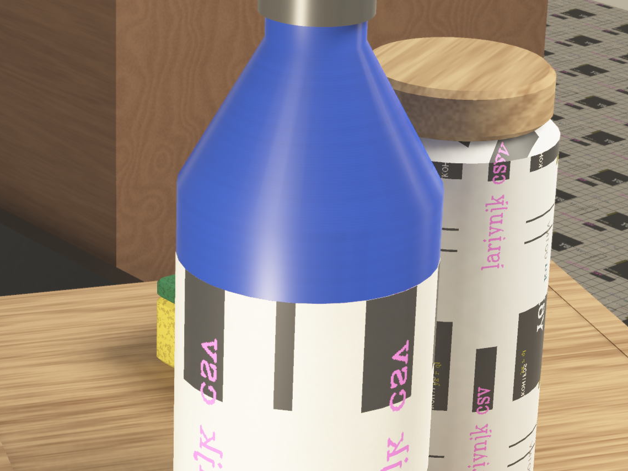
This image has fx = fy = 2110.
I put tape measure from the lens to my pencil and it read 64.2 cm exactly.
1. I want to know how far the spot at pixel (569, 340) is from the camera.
79.3 cm
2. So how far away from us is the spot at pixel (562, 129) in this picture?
535.8 cm
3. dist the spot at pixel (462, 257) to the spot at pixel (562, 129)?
479.5 cm
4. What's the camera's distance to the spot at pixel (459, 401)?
62.4 cm
